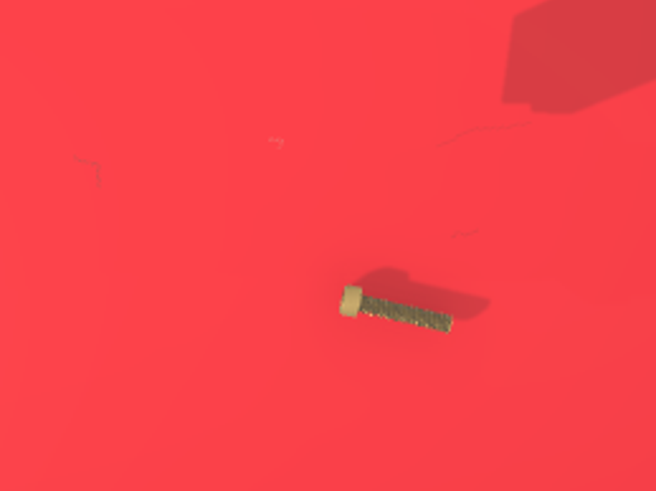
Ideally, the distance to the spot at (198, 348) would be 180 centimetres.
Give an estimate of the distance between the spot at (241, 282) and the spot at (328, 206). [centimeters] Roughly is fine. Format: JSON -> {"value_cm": 2}
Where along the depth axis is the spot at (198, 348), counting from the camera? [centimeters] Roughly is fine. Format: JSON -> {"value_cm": 17}
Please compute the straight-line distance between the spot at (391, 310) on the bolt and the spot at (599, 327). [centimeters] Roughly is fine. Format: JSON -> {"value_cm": 3}
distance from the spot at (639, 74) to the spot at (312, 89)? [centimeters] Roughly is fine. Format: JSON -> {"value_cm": 5}
